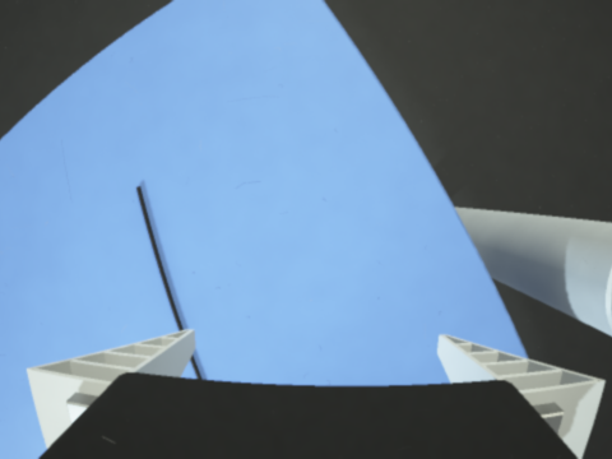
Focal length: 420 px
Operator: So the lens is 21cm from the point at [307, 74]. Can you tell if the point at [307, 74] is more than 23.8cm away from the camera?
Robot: nope
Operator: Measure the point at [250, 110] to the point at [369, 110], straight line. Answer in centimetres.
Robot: 6.2cm
